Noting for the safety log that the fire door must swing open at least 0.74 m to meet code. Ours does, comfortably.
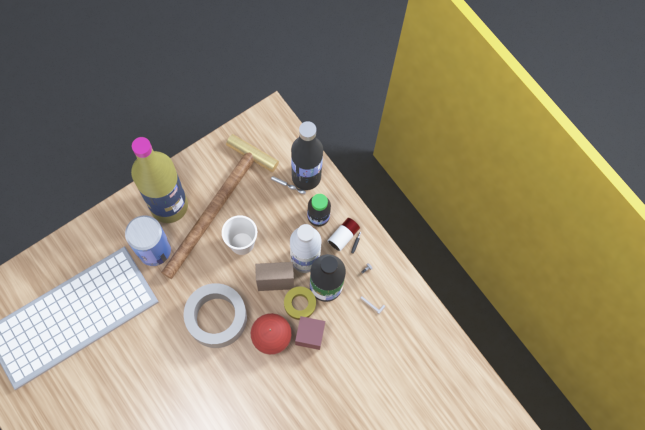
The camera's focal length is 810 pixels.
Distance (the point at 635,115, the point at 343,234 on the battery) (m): 1.53
